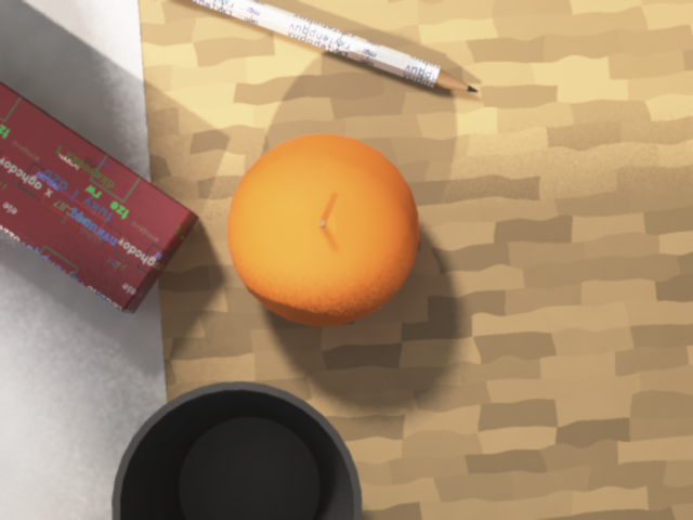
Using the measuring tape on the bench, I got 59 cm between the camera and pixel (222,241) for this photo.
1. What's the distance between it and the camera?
59 cm from the camera.
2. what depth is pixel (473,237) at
That's 59 cm.
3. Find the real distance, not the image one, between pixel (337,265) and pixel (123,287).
It comes to 7.4 cm.
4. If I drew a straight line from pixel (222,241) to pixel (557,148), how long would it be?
11.9 cm
